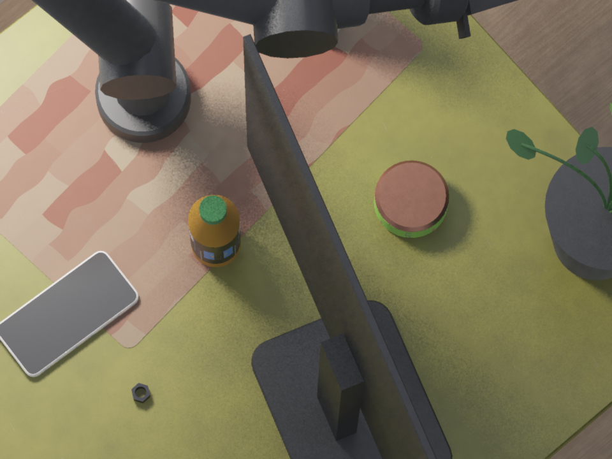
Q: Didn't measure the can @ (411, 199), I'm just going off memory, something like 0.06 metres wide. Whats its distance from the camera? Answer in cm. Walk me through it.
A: Physical size ≈ 8.4 cm
Endpoints: (374, 198), (448, 198)
Size in the image = 448 - 374 = 74 px
Focal length ≈ 2690 px
Depth = focal length · physical size / size in the image = 2690 · 8.4 / 74 = 305.4 cm
